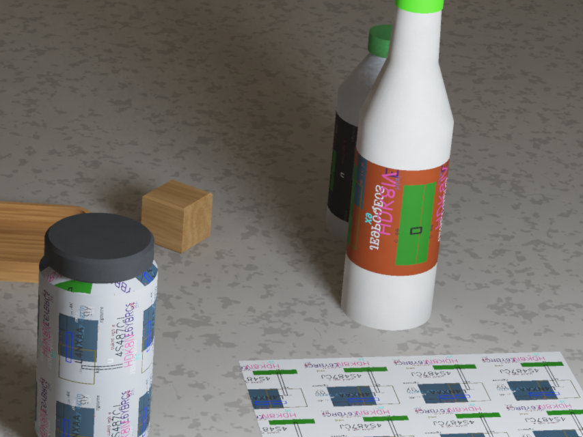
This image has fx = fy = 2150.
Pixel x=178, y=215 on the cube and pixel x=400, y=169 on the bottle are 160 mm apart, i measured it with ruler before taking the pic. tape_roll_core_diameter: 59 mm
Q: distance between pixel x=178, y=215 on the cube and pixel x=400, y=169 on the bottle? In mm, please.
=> 160 mm
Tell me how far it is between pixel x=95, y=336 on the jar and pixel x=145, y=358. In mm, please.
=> around 35 mm
